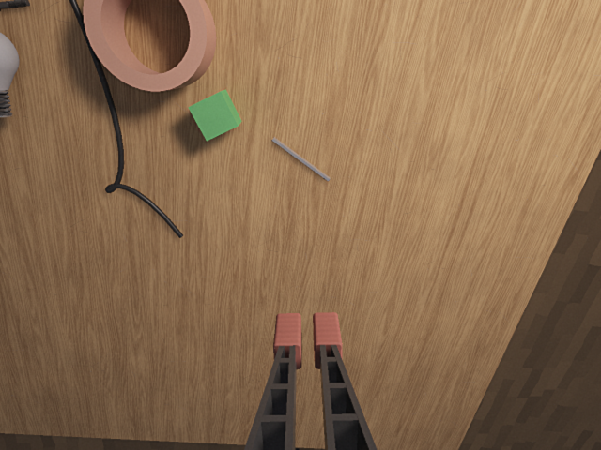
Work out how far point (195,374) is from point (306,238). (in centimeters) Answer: about 28.2 cm
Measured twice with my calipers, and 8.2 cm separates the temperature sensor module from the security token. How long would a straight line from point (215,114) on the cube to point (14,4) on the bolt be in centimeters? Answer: about 21 cm
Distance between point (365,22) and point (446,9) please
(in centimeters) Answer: about 8.2 cm
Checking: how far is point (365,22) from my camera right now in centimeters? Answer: about 35.6 cm
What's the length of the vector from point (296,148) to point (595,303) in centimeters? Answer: about 159.9 cm
